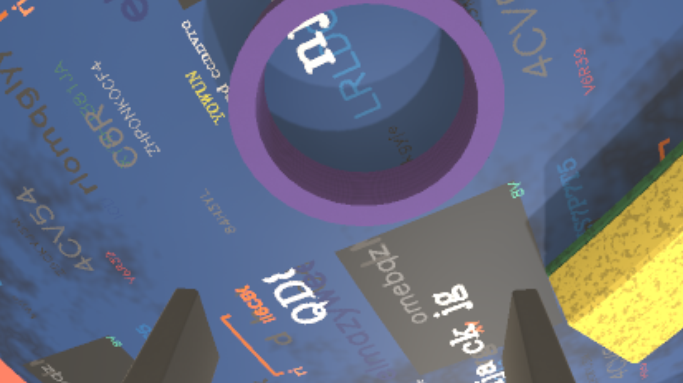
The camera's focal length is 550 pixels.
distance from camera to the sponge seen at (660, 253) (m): 0.2
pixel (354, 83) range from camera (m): 0.202
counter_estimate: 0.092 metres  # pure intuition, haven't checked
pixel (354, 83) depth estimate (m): 0.202
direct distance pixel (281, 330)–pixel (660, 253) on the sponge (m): 0.186
